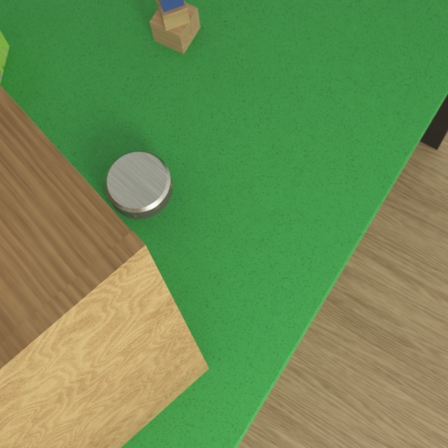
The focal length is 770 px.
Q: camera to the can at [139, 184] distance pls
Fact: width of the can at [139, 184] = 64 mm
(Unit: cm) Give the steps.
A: True size = 6.4 cm (from the question)
Opposite edges: (107, 195), (169, 174)
Size in the image = sqrt((169 - 107)**2 + (195 - 174)**2) = 65 px
Distance from the camera = focal length * true size / size in the image = 770 * 6.4 / 65 = 75.8 cm
